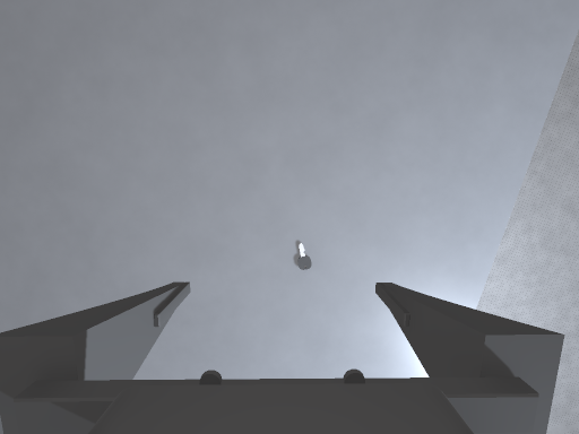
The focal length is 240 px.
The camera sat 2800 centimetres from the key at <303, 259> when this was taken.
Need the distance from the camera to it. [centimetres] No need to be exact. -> That 2800 centimetres doesn't fit this picture. I'd estimate 34 centimetres.
